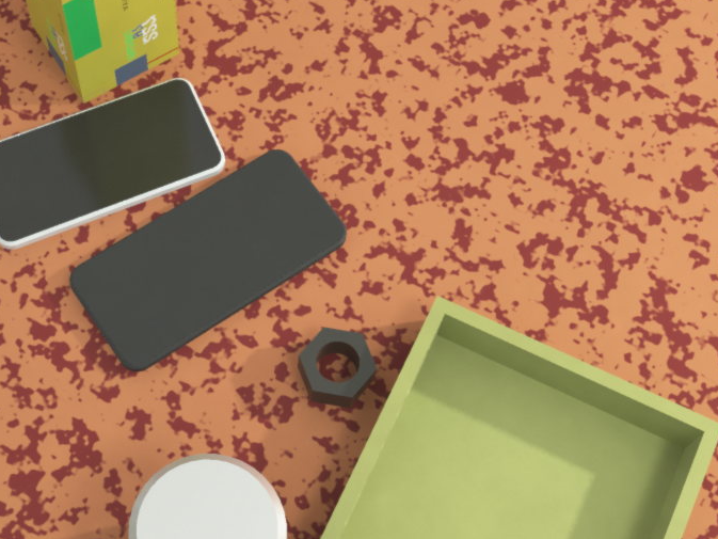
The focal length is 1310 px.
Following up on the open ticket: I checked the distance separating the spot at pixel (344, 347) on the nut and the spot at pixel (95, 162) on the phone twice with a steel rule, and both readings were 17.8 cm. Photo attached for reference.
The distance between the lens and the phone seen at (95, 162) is 73.7 cm.
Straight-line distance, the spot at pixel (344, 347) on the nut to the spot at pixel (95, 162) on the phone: 17.8 cm.
